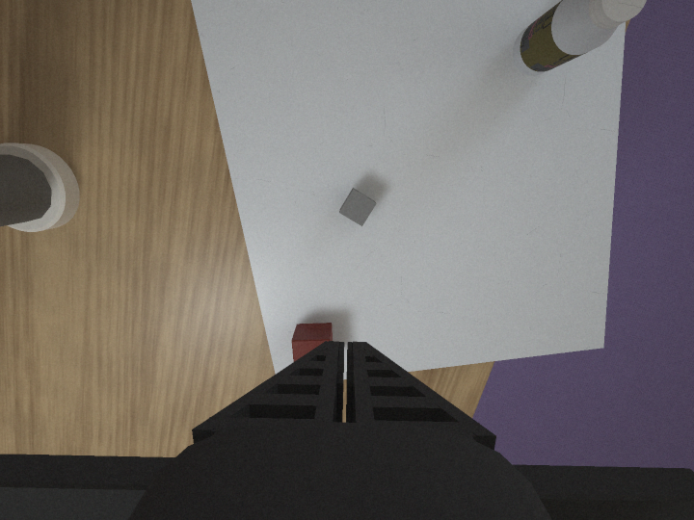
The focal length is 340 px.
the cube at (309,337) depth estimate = 37.3 centimetres
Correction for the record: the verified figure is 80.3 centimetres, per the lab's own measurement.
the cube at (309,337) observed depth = 80.3 centimetres
